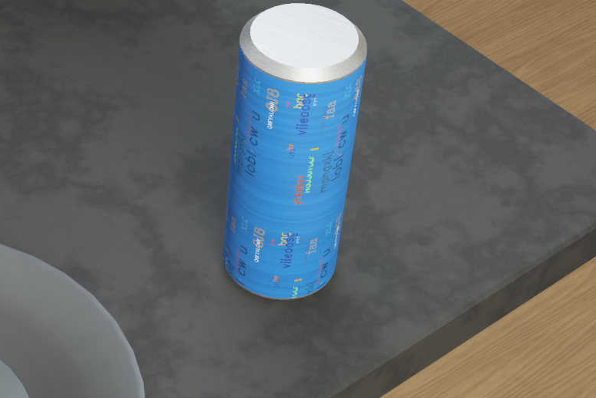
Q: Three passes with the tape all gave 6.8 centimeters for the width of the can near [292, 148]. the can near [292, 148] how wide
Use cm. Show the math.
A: Real span ≈ 6.8 cm (from the question)
There's nothing to calculate: the width is 6.8 cm.
